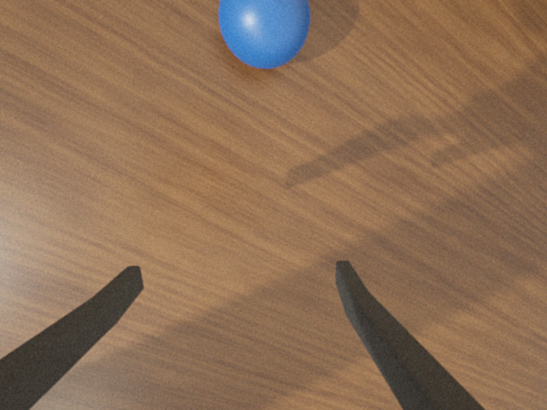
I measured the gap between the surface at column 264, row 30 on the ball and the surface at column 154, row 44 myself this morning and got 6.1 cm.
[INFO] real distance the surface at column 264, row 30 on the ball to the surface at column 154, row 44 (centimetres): 6.1
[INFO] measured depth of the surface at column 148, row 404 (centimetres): 18.5
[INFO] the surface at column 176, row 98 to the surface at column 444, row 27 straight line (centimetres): 16.4
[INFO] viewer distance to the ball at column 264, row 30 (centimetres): 12.7
